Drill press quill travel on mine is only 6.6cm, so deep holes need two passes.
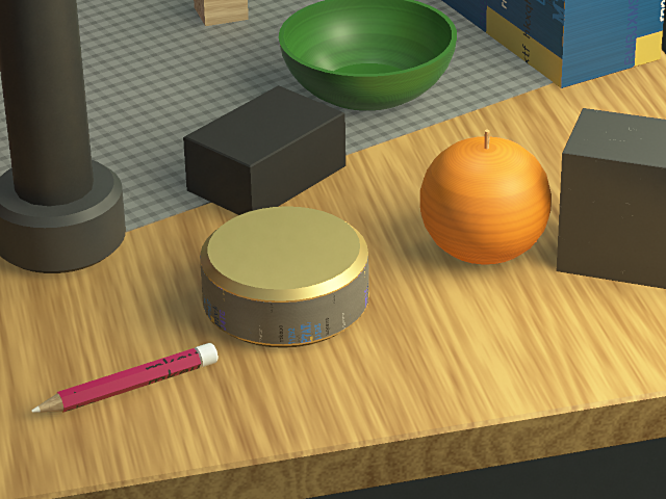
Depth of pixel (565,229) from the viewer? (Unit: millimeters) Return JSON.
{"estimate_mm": 1068}
